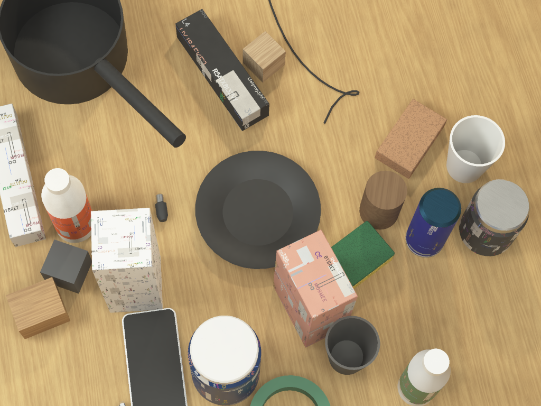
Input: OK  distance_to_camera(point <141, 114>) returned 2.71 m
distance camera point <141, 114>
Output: 2.71 m
